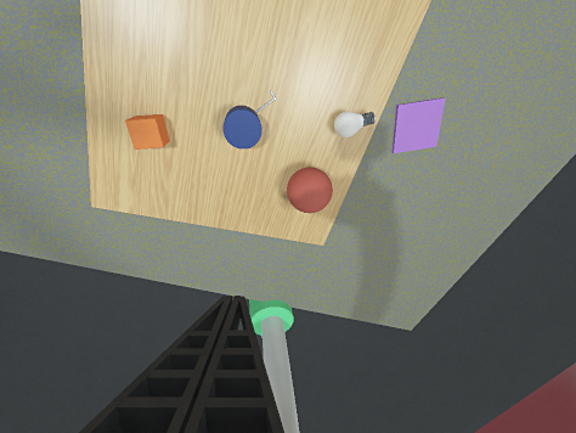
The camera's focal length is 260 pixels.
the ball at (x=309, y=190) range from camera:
34.5 cm.
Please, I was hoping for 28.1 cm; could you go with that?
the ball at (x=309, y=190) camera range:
34.5 cm.
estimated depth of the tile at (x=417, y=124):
38.5 cm.
